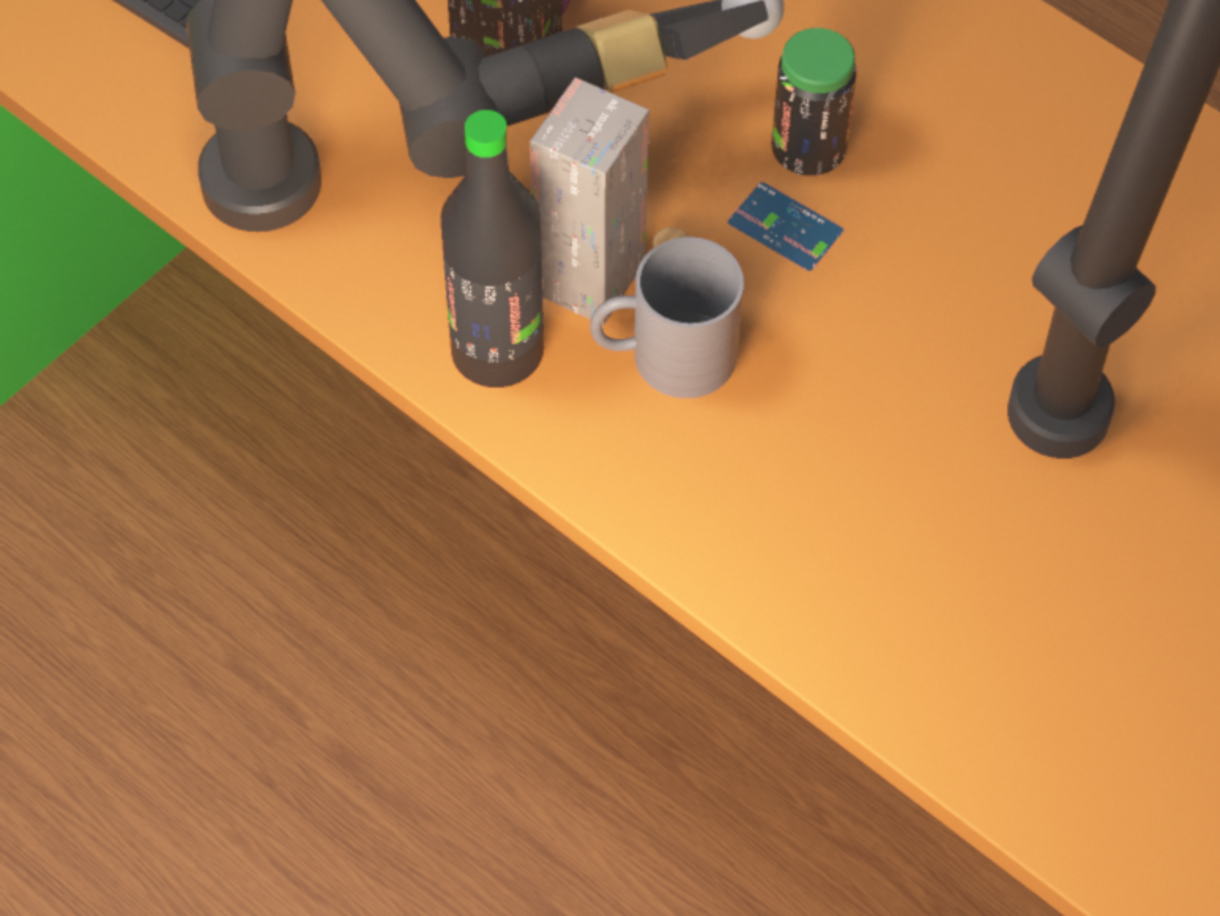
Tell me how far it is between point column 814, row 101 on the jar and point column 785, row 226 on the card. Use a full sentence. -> Going straight from point column 814, row 101 on the jar to point column 785, row 226 on the card covers 0.12 metres.
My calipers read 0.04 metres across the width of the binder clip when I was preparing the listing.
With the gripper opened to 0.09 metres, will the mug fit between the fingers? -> no
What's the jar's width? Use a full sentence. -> For the jar, the width is 0.06 metres.
